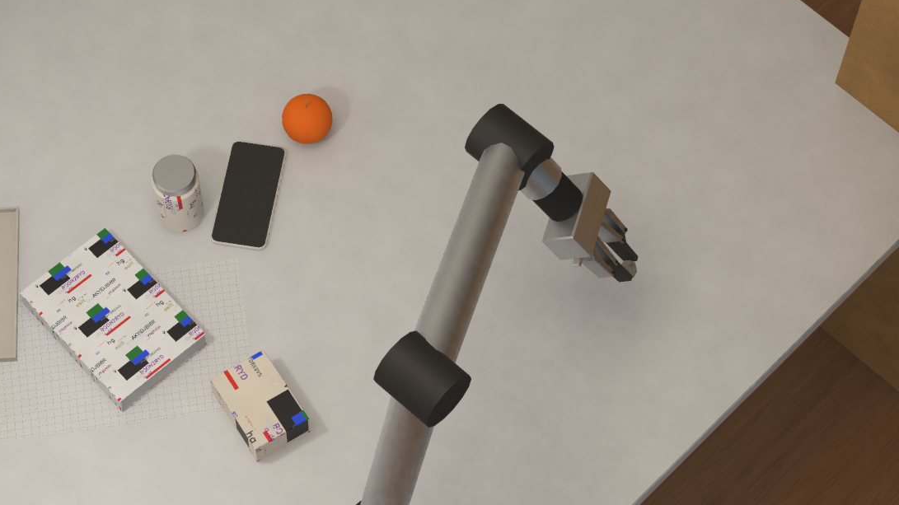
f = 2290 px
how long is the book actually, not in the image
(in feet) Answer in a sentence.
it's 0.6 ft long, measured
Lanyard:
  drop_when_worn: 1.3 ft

You said it's 0.6 ft.

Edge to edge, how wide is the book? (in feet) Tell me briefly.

0.4 ft wide.

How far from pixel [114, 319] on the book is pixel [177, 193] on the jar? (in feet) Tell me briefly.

0.5 ft

